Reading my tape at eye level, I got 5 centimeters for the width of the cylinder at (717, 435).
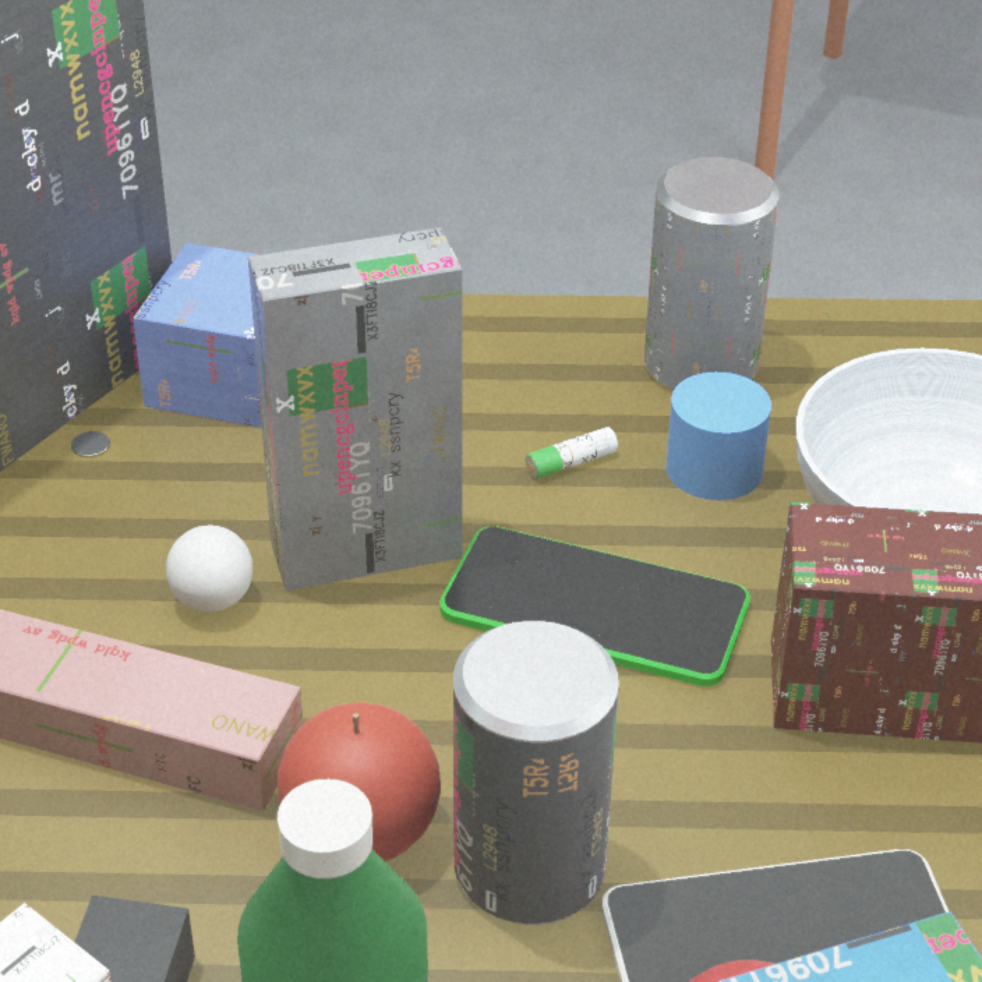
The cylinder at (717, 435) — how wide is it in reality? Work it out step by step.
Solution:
Physical size = 5.0 cm (your figure)
So the width is 5.0 cm.
